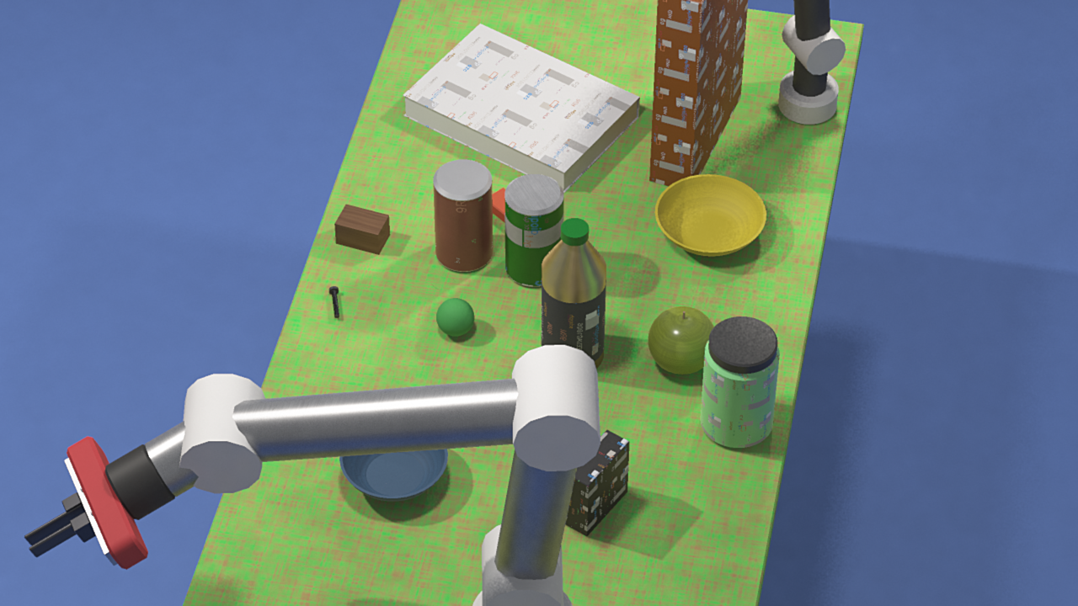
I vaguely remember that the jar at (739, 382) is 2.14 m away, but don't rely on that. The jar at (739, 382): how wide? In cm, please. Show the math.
Depth: about 295.8 cm
Edges: (703, 378), (776, 385)
Size in the image = sqrt((776 - 703)^2 + (385 - 378)^2) = 73 px
Focal length: about 2800 px
True size = depth * size in the image / focal length = 295.8 * 73 / 2800 = 7.7 cm
